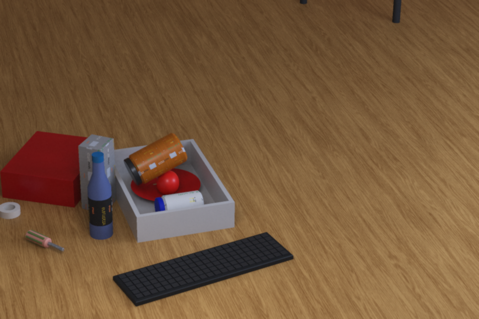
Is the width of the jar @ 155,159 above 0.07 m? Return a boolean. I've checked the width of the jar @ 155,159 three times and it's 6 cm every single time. False
